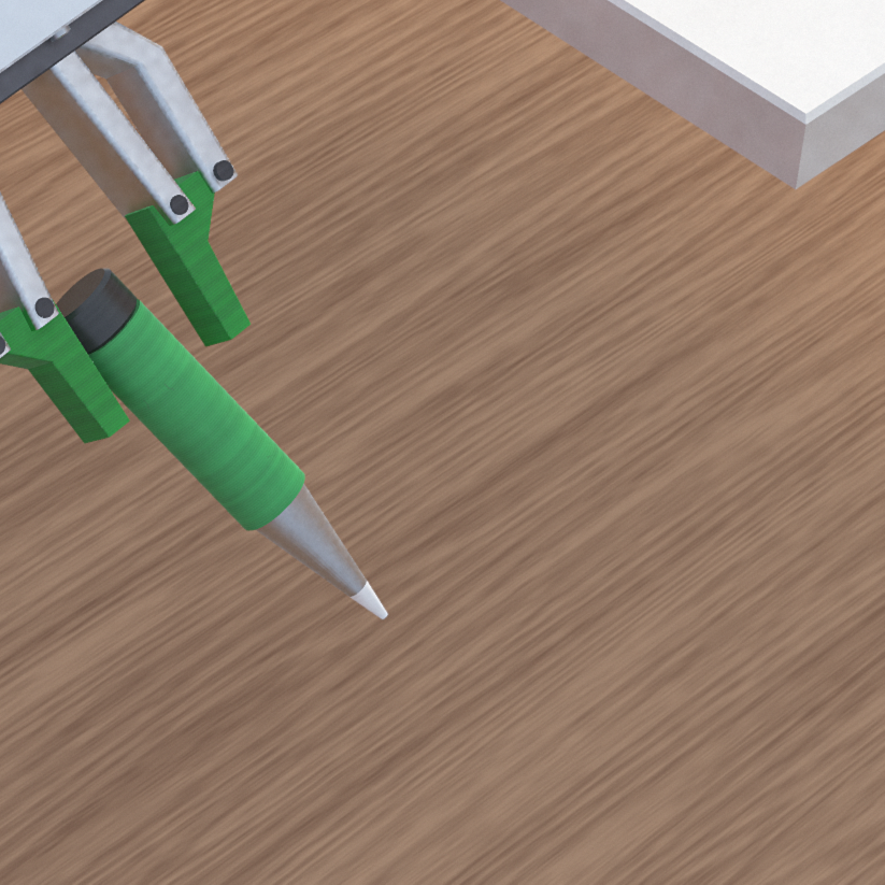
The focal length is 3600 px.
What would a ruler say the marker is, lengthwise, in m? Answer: 0.106
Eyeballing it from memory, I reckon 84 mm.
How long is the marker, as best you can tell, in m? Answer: 0.106
